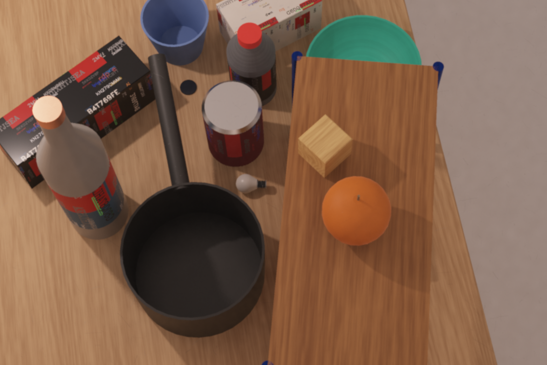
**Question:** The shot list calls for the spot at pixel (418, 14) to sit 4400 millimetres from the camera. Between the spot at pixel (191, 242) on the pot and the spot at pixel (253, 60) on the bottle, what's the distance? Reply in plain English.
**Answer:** A string stretched from the spot at pixel (191, 242) on the pot to the spot at pixel (253, 60) on the bottle would measure 242 millimetres.

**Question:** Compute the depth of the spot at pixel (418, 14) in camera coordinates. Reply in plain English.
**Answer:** The spot at pixel (418, 14) is at a depth of 2181 millimetres.

